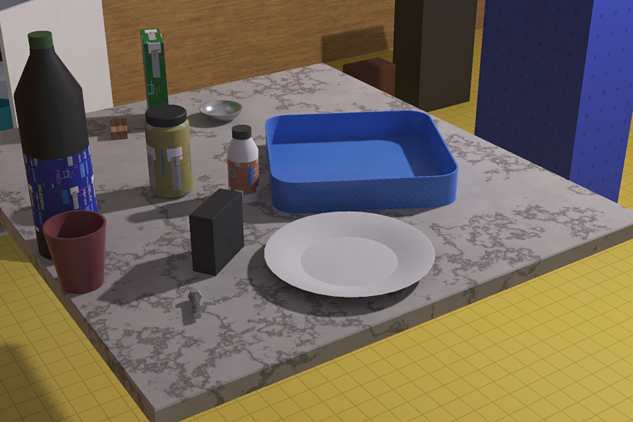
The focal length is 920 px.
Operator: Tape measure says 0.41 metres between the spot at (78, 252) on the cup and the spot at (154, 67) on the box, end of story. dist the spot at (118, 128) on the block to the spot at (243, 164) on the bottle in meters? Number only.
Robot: 0.265
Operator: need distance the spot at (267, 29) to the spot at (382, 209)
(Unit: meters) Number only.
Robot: 2.1
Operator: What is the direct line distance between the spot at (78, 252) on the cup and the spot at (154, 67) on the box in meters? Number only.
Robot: 0.41
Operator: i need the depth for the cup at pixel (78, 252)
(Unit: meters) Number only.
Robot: 0.843
